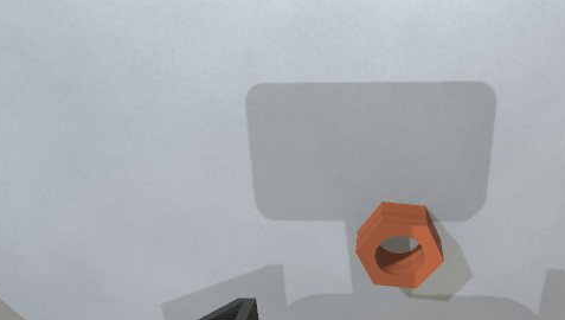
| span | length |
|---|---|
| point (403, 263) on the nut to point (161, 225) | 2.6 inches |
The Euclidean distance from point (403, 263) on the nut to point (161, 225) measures 2.6 inches.
